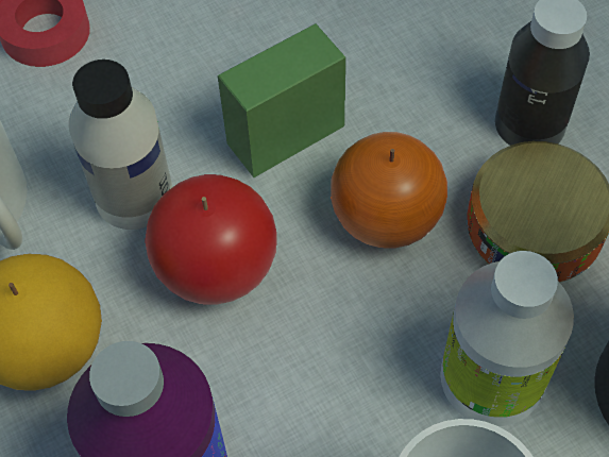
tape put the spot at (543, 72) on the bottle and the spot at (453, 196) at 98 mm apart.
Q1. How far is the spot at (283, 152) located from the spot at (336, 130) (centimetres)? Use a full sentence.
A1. A straight line from the spot at (283, 152) to the spot at (336, 130) would be 4.2 cm long.

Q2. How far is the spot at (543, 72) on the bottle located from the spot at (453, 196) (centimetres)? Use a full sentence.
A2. A string stretched from the spot at (543, 72) on the bottle to the spot at (453, 196) would measure 9.8 cm.

